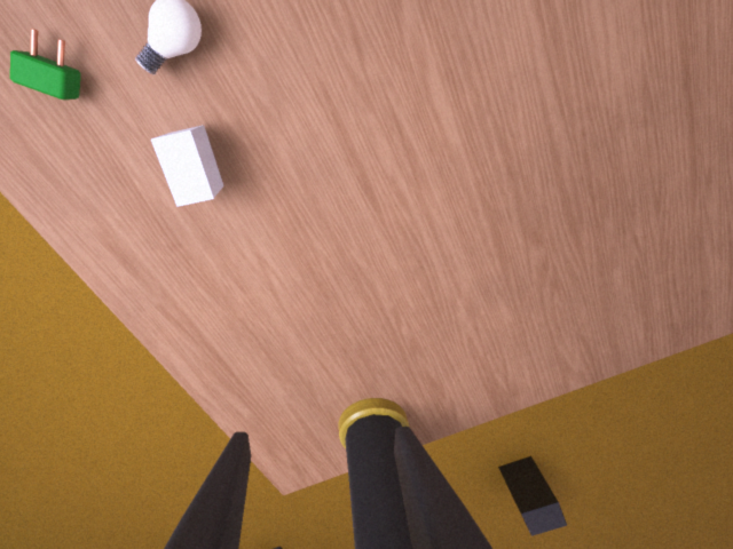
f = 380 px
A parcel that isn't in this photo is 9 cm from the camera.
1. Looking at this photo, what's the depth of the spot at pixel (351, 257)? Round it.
About 39 cm.
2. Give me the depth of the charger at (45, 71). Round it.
I'd estimate 25 cm.
